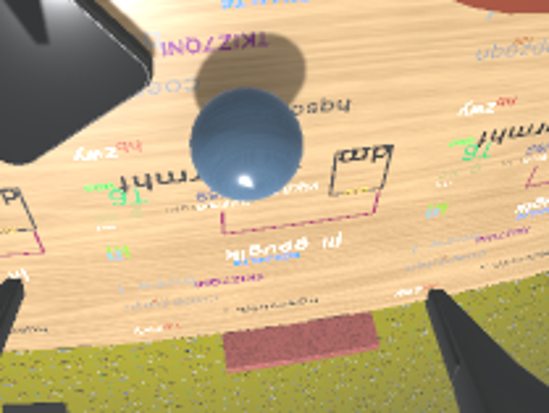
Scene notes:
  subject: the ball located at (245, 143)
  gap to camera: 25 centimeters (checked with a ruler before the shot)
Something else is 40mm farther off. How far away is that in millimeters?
290mm
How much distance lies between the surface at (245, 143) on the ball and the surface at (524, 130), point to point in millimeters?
184mm
